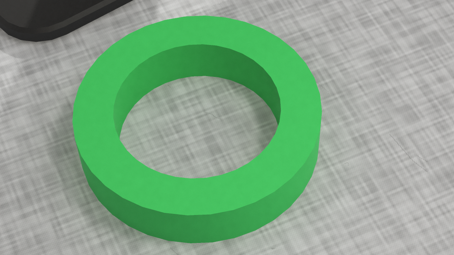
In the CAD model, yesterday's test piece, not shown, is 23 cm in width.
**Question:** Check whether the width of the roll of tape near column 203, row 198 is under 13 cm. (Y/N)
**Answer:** Y.

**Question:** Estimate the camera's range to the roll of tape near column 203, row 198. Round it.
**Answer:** 41 cm.

